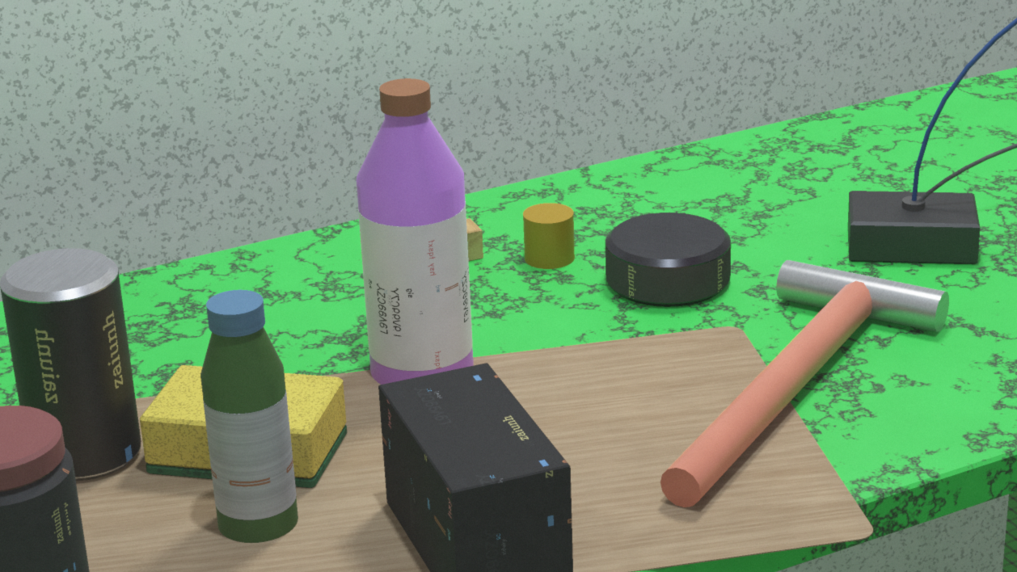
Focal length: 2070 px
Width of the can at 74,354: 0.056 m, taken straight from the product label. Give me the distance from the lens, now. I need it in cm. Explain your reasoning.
Physical span = 5.6 cm (given)
Edges: (15, 373), (129, 355)
Span in pixels = √((129 − 15)² + (373 − 355)²) = 115 px
Distance from the camera = focal length × physical span / span in pixels = 2070 × 5.6 / 115 = 100.8 cm
